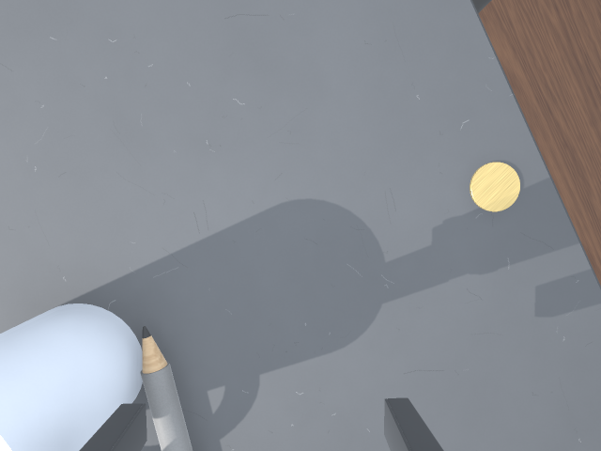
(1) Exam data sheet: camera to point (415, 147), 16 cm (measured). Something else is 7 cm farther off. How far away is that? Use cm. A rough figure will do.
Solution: 23 cm
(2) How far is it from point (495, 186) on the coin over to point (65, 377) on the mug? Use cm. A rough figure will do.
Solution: 16 cm
